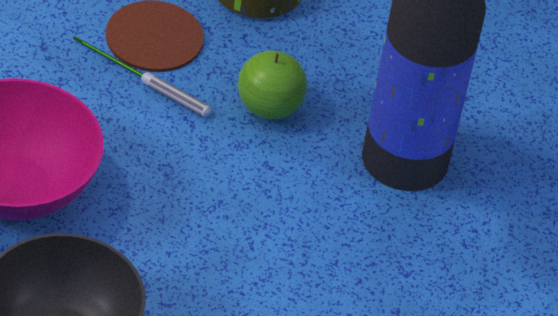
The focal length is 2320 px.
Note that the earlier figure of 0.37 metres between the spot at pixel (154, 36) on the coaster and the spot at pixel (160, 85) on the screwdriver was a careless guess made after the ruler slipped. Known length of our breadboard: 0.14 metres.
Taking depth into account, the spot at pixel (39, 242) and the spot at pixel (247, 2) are 0.36 metres apart.
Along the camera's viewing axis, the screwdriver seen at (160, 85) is 2.02 metres out.
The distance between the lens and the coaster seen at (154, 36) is 2.07 metres.
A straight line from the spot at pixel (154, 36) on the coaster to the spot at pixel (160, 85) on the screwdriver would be 0.07 metres long.
